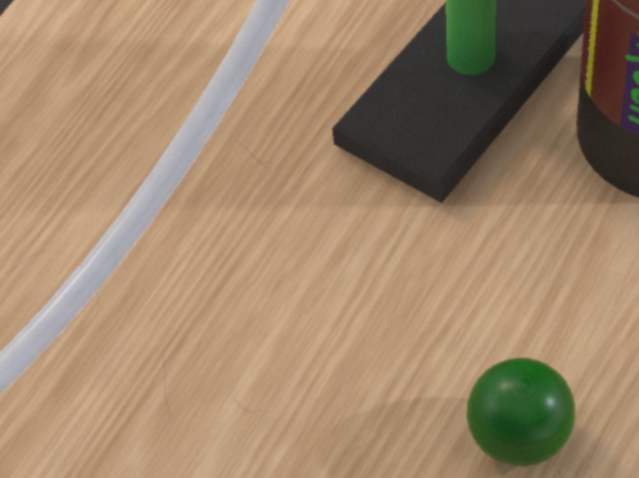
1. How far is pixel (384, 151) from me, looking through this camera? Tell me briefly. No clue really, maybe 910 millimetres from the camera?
700 millimetres from the camera.
